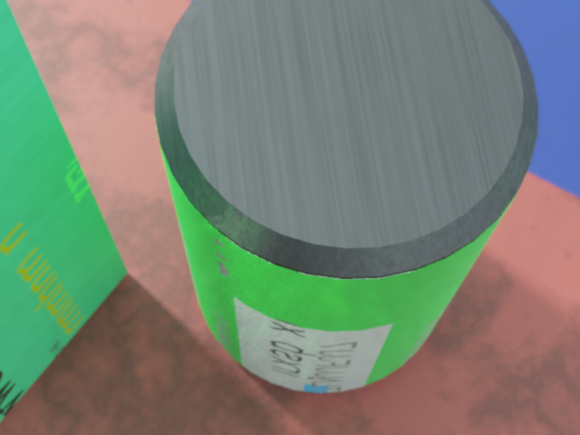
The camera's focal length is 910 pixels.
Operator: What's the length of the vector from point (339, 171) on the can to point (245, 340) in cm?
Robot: 7.6
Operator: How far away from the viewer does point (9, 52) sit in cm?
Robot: 15.6
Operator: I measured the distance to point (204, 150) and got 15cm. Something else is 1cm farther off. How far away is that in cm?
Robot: 16
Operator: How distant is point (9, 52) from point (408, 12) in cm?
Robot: 6.8
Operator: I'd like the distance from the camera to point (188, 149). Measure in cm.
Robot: 15
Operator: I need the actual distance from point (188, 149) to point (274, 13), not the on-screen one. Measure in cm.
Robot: 3
